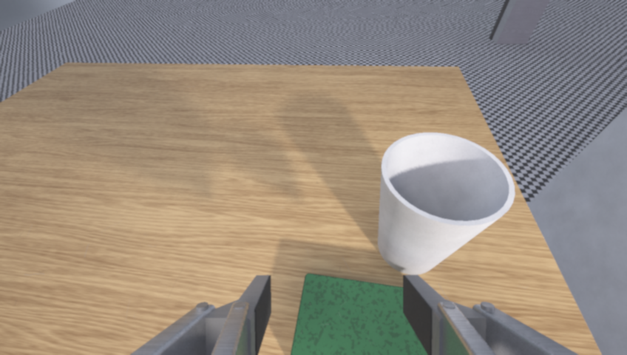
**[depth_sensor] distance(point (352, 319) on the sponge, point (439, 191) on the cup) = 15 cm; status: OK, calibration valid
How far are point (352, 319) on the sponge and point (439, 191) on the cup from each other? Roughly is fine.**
15 cm

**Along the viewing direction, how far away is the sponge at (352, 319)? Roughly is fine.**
21 cm

